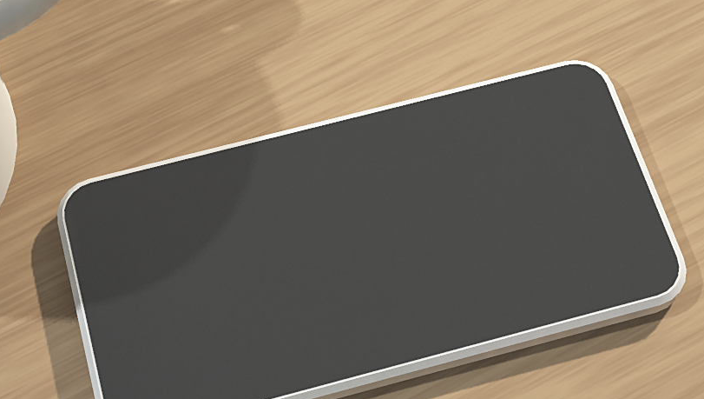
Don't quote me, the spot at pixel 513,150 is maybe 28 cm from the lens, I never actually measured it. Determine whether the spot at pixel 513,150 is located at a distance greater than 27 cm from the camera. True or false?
true
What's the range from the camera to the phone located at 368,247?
The phone located at 368,247 sits about 34.7 cm away.
